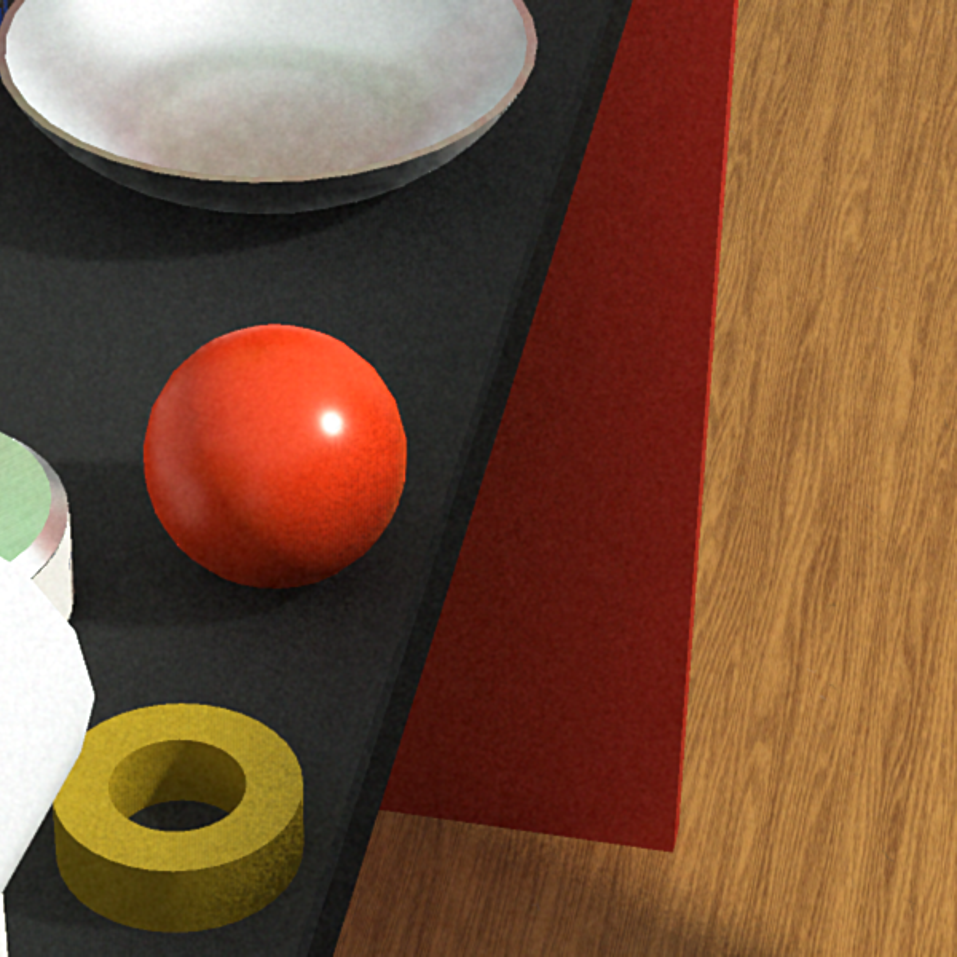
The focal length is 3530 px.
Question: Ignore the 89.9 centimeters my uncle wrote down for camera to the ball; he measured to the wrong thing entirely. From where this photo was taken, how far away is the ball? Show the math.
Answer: True size ~ 6.5 cm
Edge pixels: (144, 456), (405, 456)
Size in pixels = 405 - 144 = 261 px
Depth = focal length * true size / size in pixels = 3530 * 6.5 / 261 = 87.9 cm
